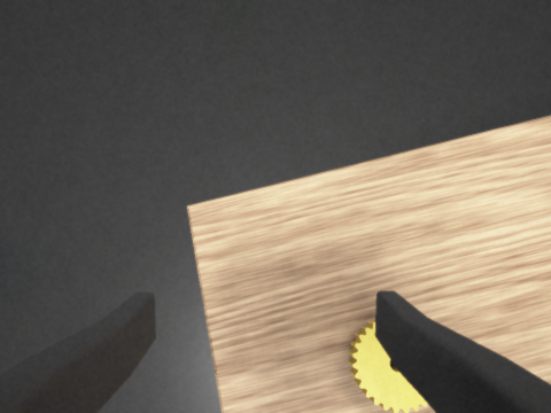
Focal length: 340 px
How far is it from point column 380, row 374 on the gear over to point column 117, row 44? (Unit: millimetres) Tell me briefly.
roughly 1606 millimeters

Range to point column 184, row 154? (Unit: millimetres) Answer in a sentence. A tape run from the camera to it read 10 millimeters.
About 1236 millimeters, going by the photo. Is 10 millimeters a typo?

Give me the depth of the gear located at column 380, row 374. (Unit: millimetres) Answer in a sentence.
I'd say 197 millimeters.

